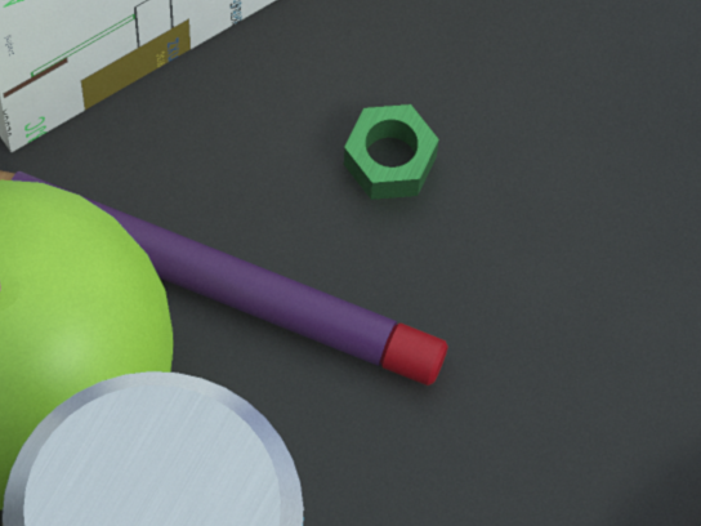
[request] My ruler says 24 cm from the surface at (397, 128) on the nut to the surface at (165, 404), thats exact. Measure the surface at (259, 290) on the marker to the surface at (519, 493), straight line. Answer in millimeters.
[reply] 100 millimetres
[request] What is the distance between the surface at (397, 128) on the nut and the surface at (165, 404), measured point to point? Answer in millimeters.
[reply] 240 millimetres
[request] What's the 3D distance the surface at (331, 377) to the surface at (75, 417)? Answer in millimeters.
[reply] 206 millimetres
